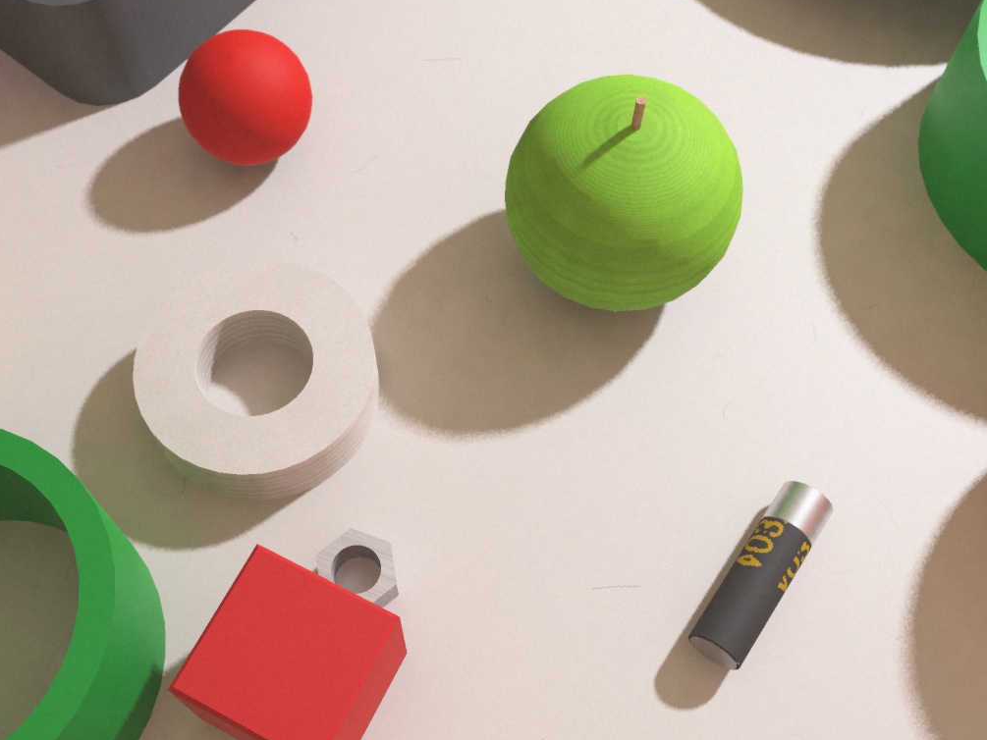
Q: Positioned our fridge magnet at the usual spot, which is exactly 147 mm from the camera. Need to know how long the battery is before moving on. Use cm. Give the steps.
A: Distance ~ 29.5 cm
Edges: (710, 658), (813, 487)
Apparent span = sqrt((813 - 710)**2 + (658 - 487)**2) = 200 px
Focal length ~ 1170 px
Physical span = distance * apparent span / focal length = 29.5 * 200 / 1170 = 5.0 cm
